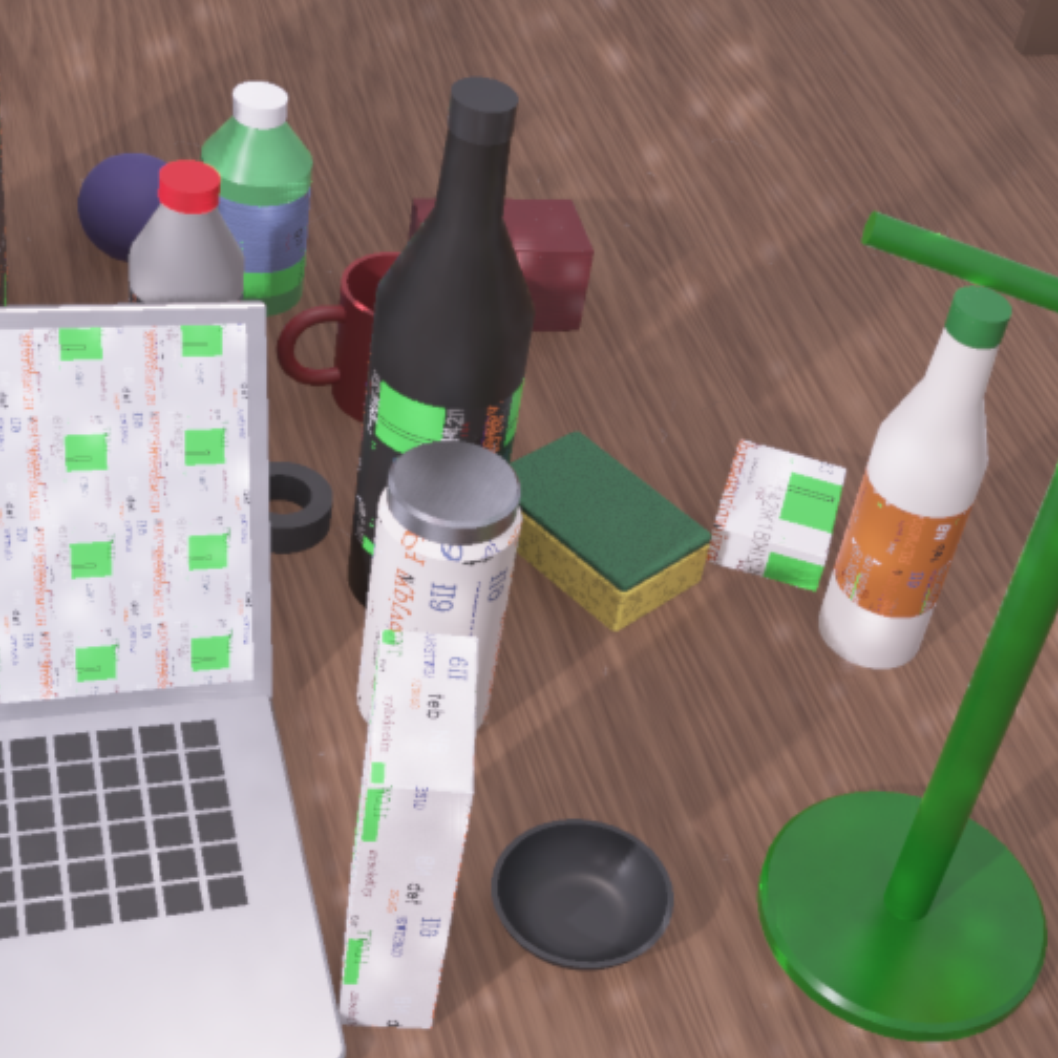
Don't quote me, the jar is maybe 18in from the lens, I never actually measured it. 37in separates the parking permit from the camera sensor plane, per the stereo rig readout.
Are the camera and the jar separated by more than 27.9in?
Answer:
Yes
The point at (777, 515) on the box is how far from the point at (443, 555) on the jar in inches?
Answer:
Around 11.2in
